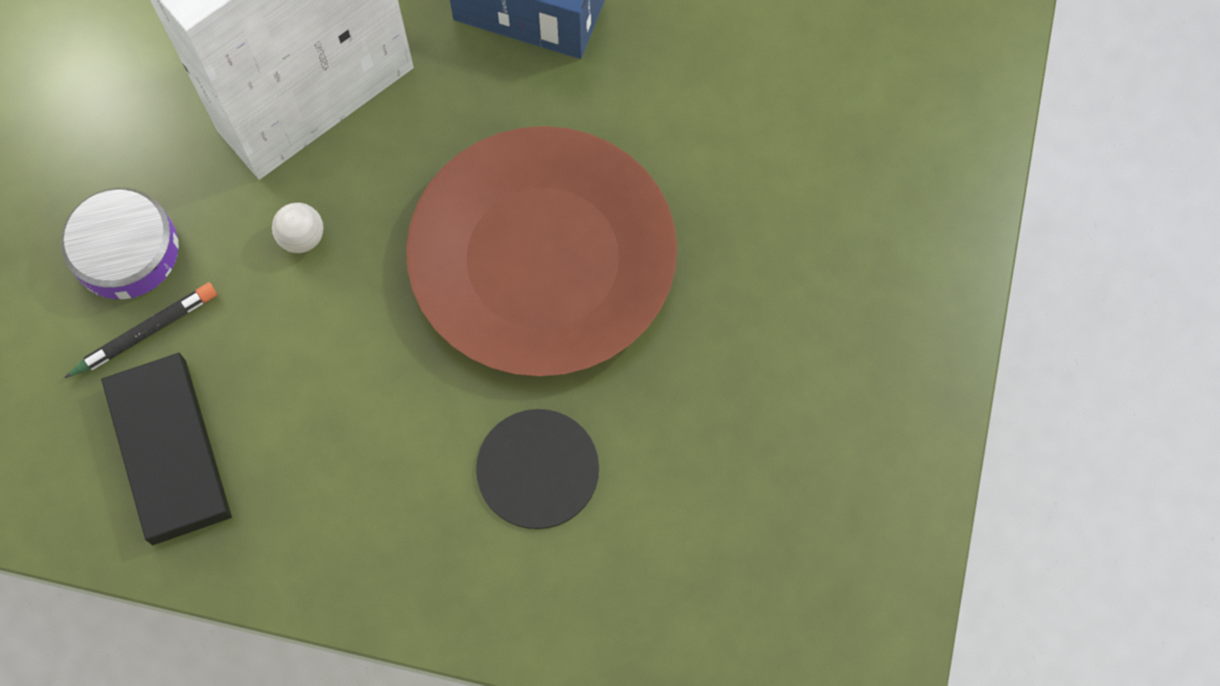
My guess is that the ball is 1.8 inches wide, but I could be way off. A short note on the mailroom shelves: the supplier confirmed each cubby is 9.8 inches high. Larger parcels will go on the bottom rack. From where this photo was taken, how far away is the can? Approximately 47.7 inches
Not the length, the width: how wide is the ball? Approximately 1.5 inches
